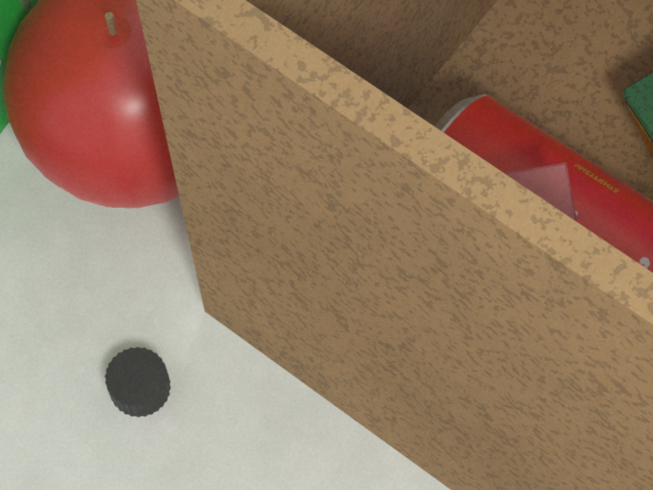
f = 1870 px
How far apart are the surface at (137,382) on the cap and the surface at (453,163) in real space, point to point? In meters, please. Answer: approx 0.229m
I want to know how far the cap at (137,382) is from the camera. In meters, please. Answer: It's 0.611m away.
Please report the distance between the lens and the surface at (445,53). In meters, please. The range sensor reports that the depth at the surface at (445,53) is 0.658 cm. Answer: About 0.658m, going by the photo. Is 0.658 cm a typo?
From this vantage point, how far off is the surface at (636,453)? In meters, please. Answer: That's 0.464m.
